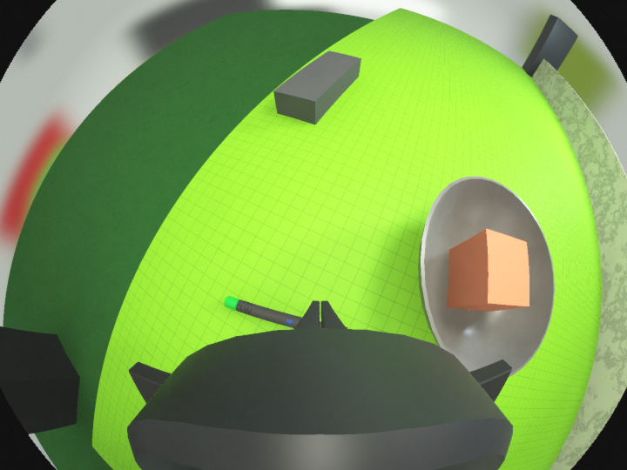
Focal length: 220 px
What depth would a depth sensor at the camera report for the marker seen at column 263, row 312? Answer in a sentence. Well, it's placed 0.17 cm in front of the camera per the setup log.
About 0.172 meters, going by the photo. Is 0.17 cm a typo?
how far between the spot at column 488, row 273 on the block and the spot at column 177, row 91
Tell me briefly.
About 2.569 meters.
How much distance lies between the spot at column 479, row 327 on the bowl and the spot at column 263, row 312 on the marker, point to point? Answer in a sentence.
I get 0.217 meters.
